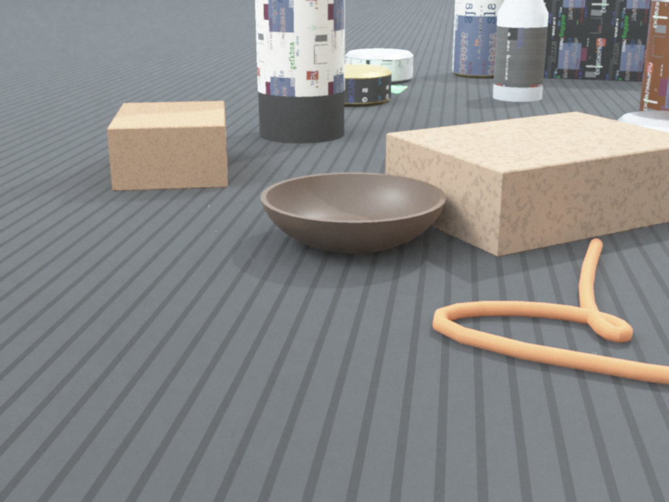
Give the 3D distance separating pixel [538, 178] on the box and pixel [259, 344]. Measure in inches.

Approximately 7.4 inches

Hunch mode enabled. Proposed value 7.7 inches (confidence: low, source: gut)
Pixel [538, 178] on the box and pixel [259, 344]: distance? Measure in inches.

Approximately 7.4 inches

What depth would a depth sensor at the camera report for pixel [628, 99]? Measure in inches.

Approximately 37.5 inches

